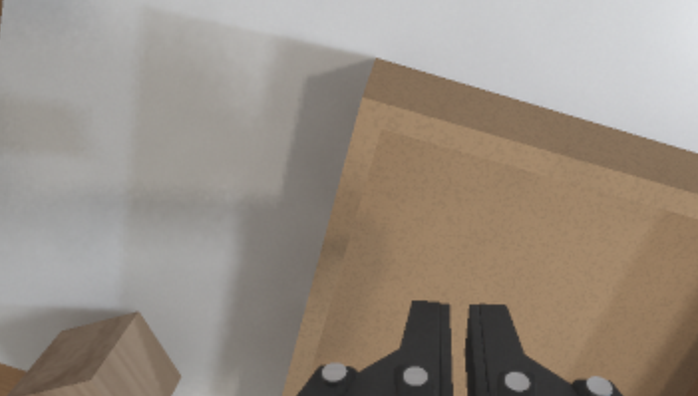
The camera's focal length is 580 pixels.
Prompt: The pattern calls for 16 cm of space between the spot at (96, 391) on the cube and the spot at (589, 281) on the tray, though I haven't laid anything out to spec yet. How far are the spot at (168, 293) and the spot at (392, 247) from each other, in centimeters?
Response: My estimate is 9 cm.

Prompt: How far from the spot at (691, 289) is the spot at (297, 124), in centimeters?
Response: Roughly 15 cm in a straight line.

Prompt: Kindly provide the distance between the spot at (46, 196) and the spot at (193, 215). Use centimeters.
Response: My estimate is 5 cm.

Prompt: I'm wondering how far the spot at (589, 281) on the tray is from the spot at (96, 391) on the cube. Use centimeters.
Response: I'd say 17 cm.

